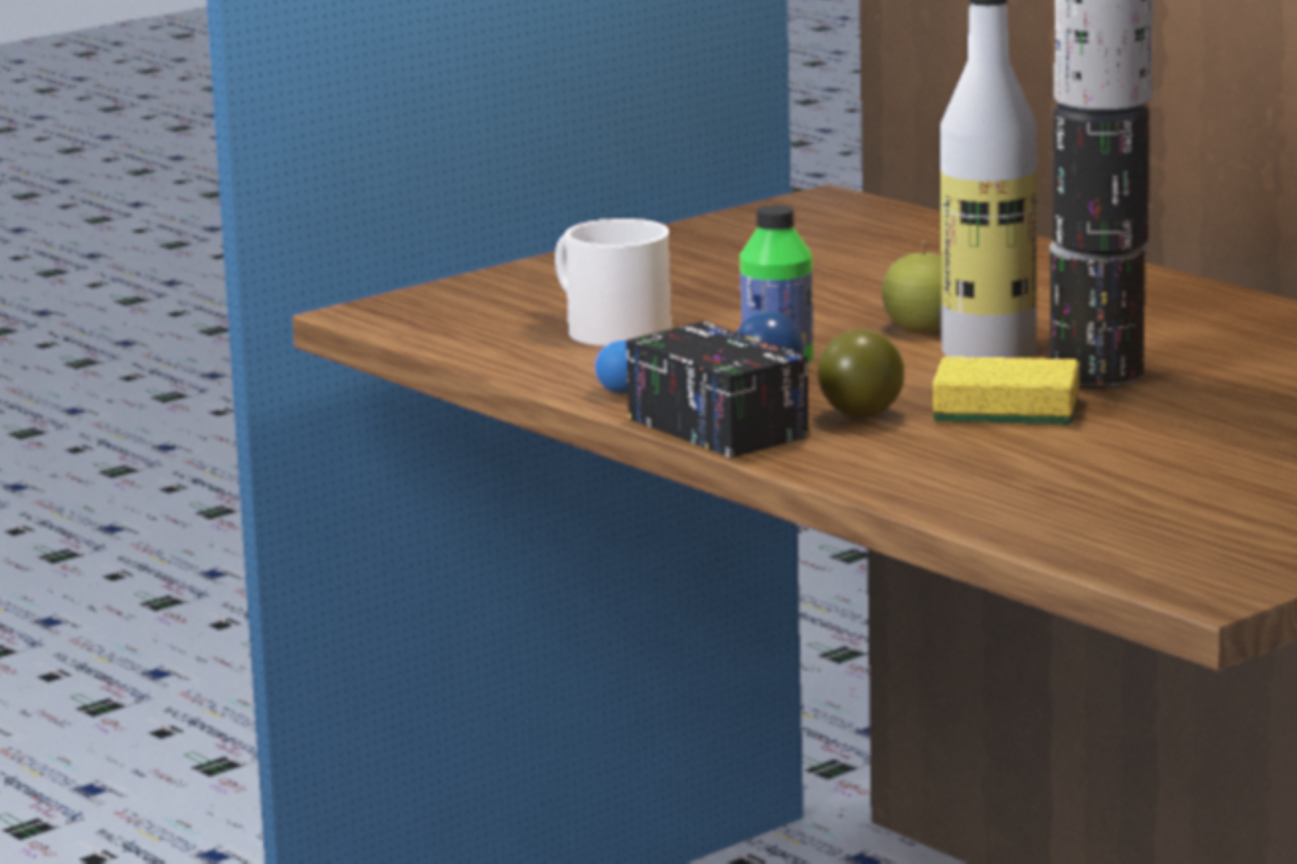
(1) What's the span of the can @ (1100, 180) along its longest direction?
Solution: 0.4 feet
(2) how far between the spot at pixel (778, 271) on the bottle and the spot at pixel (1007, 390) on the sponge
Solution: 0.8 feet
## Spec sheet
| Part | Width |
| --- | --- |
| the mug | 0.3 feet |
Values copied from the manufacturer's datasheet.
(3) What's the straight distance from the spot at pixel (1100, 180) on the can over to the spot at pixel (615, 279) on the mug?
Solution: 1.5 feet
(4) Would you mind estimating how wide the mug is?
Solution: 0.3 feet
